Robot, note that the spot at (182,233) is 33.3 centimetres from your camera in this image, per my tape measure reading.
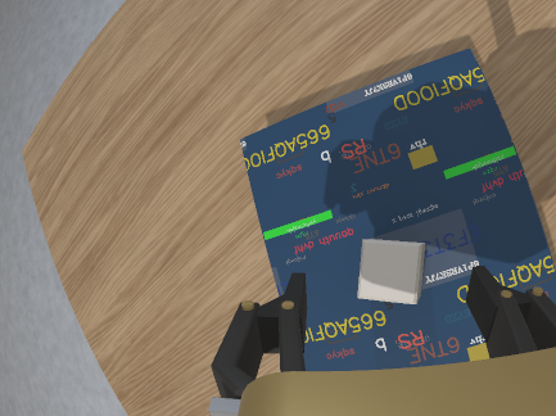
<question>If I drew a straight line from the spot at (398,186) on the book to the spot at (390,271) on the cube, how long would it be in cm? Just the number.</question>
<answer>5.8</answer>
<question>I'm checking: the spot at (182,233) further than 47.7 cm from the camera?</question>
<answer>nope</answer>
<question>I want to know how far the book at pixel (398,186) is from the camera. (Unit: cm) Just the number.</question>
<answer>21.8</answer>
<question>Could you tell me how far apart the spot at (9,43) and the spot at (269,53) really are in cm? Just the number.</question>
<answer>279.7</answer>
